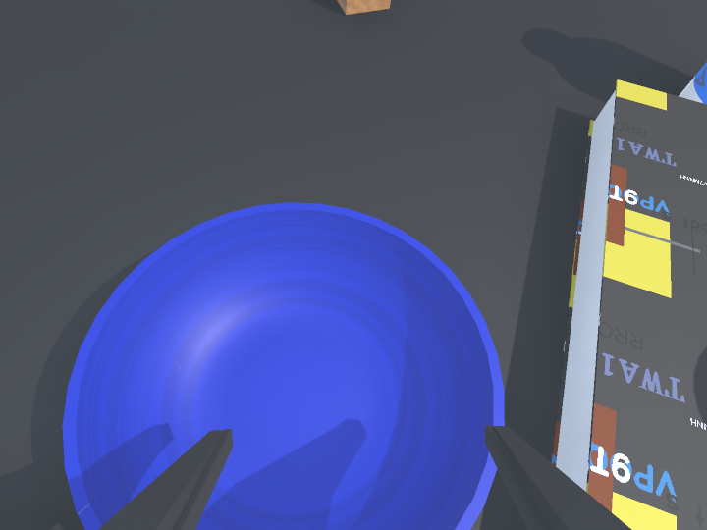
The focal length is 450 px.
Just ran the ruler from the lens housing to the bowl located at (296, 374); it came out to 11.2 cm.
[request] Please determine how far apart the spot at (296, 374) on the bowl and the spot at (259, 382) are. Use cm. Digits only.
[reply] 0.9
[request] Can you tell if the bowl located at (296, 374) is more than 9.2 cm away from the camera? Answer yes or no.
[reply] yes
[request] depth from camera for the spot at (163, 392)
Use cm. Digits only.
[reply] 10.2
